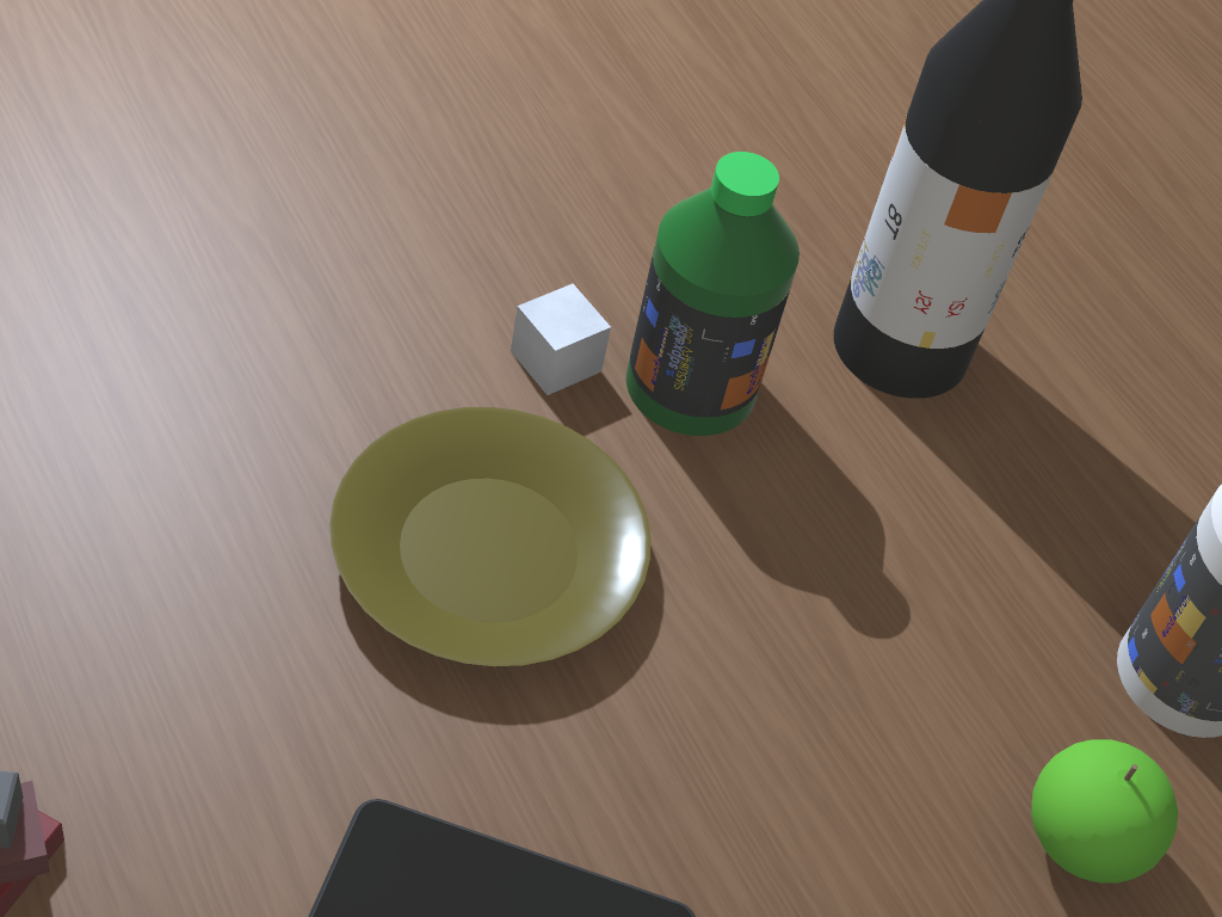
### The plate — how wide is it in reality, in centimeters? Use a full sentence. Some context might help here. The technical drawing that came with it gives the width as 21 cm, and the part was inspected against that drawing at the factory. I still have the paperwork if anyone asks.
Measured across, the plate comes to 21 cm.

